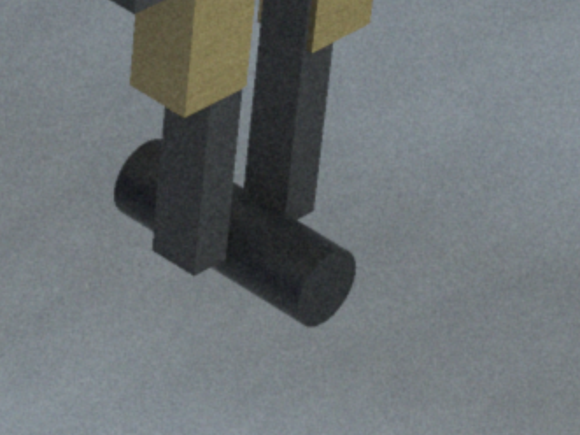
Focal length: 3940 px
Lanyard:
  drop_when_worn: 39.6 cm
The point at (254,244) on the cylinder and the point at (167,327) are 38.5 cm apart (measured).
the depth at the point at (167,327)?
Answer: Around 121.1 cm.
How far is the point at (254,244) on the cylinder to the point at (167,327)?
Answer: 38.5 cm.
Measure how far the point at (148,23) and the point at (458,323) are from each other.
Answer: Around 35.1 cm.
